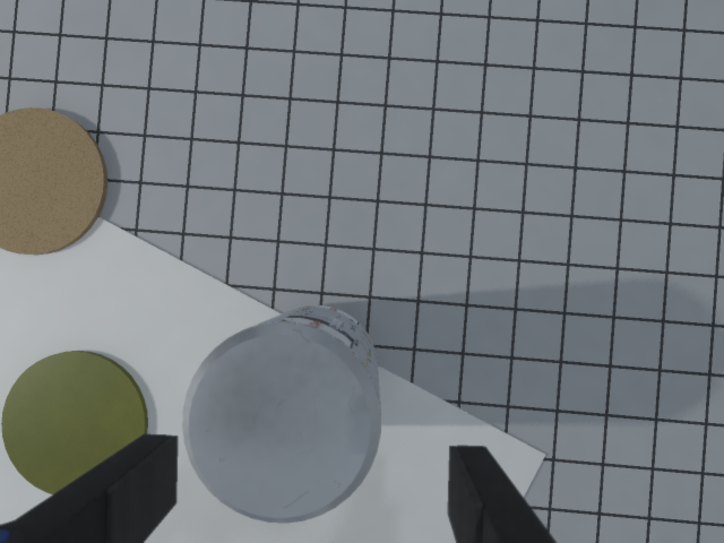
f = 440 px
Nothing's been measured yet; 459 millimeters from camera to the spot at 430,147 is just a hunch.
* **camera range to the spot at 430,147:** 269 millimeters.
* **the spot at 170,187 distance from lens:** 272 millimeters.
